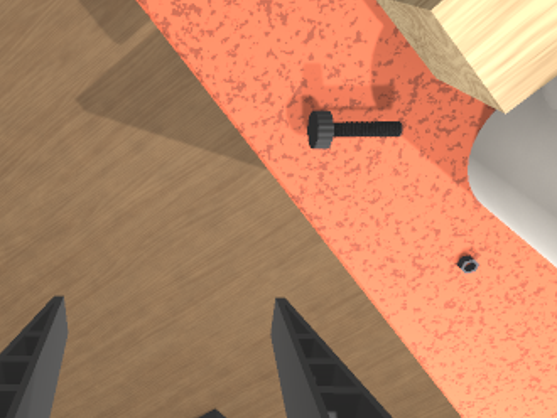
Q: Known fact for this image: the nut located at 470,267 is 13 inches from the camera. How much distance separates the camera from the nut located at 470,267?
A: 13 inches.
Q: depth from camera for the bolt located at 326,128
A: About 10 inches.
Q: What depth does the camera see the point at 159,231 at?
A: About 48 inches.
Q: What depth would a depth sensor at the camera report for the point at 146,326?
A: About 54 inches.
